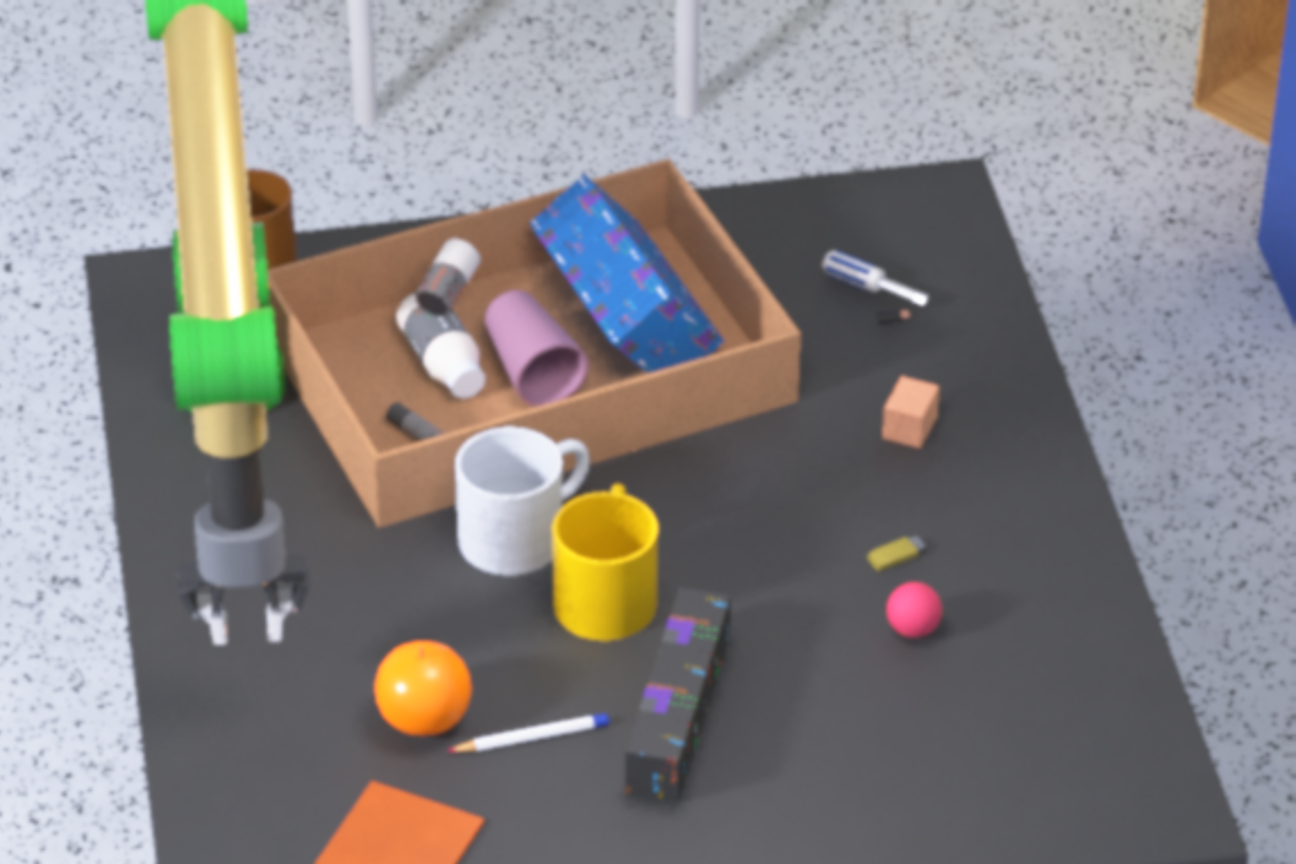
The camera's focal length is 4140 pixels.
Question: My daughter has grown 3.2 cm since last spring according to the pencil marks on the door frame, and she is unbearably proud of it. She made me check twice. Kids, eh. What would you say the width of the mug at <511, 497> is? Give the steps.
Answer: Distance: about 331.2 cm
Opposite edges: (459, 501), (564, 501)
Apparent span = 564 - 459 = 105 px
Physical span = distance * apparent span / focal length = 331.2 * 105 / 4140 = 8.4 cm
